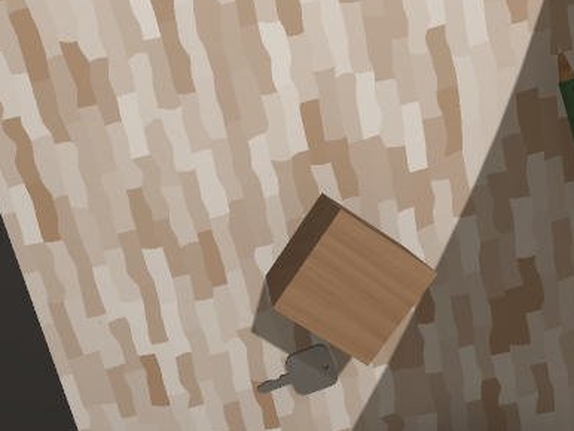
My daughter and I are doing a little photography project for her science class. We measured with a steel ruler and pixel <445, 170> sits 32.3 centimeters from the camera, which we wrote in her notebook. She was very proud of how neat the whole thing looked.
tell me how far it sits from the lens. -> 32.3 centimeters
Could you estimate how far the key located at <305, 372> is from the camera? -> approximately 33.3 centimeters
